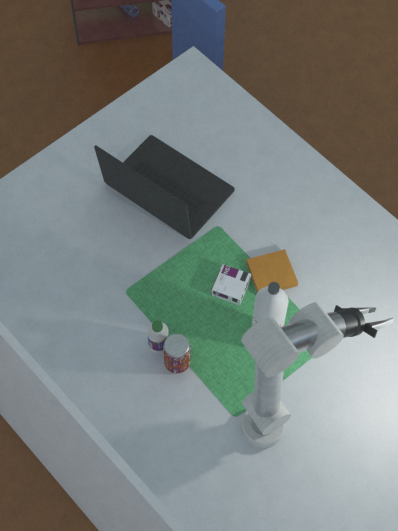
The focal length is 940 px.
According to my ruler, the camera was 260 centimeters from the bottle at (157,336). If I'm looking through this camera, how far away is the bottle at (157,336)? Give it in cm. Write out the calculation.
Depth ≈ 260.0 cm (given)
There's nothing to calculate: the depth is 260.0 cm.
